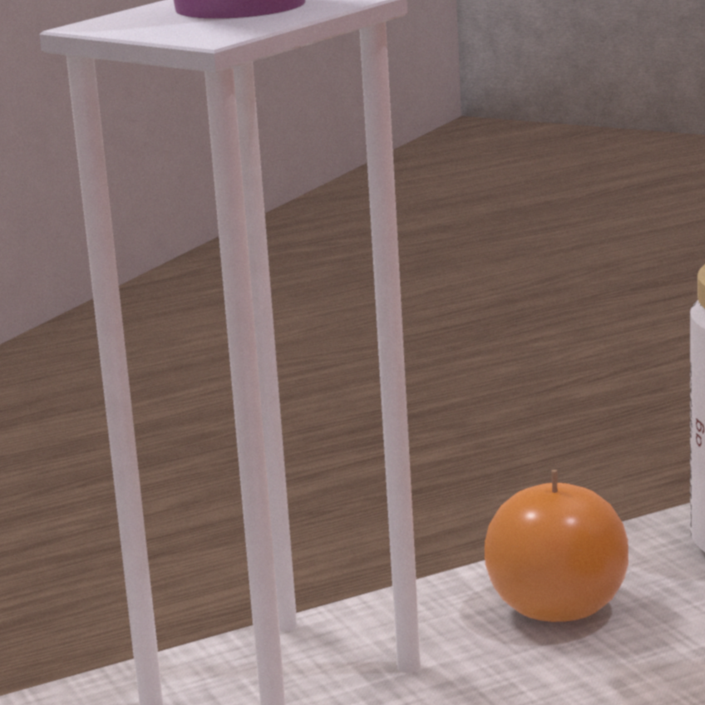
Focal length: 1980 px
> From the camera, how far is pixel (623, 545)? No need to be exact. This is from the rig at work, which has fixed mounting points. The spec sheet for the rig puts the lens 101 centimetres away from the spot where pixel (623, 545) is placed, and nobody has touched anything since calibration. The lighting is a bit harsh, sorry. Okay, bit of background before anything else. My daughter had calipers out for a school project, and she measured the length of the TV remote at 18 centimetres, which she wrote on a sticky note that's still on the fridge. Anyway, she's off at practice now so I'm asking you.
101 centimetres.
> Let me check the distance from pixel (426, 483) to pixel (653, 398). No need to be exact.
52 centimetres.
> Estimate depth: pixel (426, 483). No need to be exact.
323 centimetres.
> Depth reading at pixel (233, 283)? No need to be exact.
83 centimetres.
